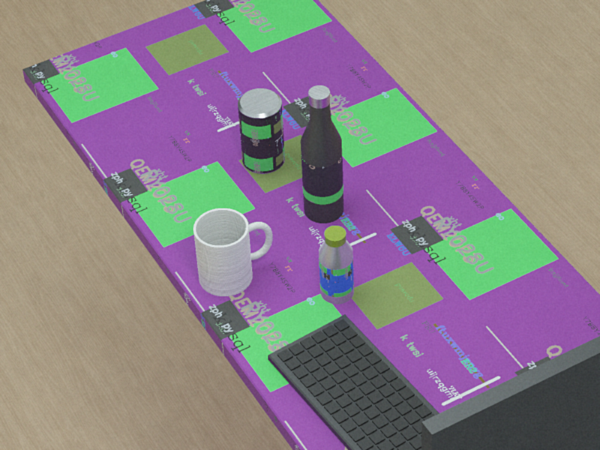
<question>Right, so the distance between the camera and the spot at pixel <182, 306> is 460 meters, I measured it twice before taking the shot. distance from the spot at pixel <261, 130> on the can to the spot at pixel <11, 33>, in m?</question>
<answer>1.63 meters</answer>
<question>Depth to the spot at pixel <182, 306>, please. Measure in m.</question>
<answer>I think there's been a mix-up: it looks like 3.61 meters, not 460 meters.</answer>
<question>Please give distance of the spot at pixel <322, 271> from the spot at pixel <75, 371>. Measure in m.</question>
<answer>1.05 meters</answer>
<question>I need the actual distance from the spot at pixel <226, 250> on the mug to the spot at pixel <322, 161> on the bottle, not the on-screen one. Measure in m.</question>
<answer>0.2 meters</answer>
